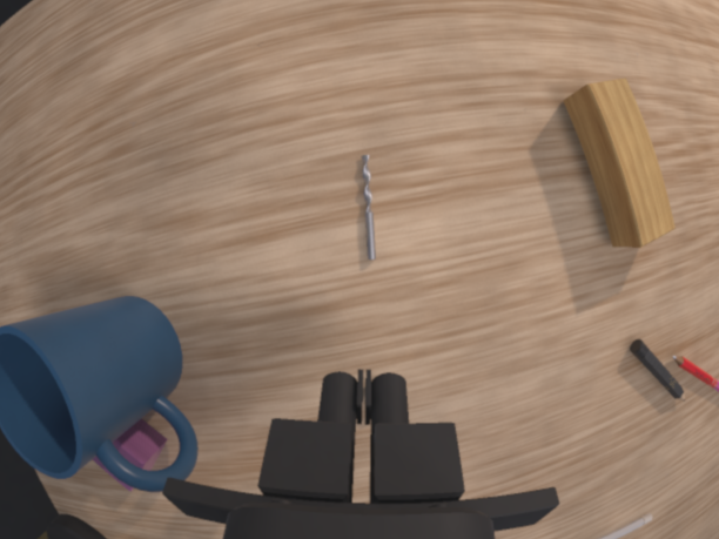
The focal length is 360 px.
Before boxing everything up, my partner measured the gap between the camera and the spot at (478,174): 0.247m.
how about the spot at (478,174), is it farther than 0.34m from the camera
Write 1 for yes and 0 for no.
0
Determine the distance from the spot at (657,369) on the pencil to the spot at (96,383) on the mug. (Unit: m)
0.431
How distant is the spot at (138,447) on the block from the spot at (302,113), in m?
0.291
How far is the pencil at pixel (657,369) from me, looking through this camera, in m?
0.246
